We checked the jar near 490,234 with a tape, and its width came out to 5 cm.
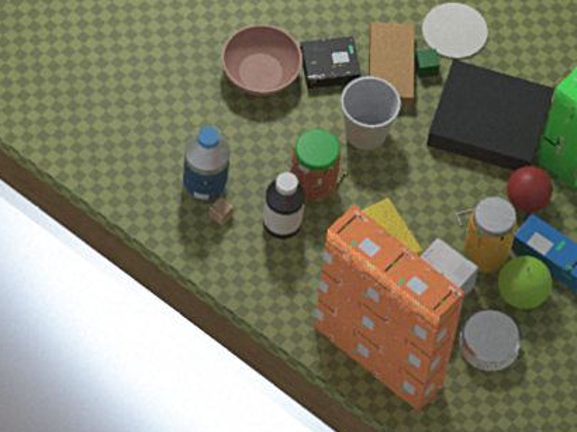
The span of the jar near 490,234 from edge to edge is 5 cm.
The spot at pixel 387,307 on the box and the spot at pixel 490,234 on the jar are 21 cm apart.
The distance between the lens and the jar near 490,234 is 354 cm.
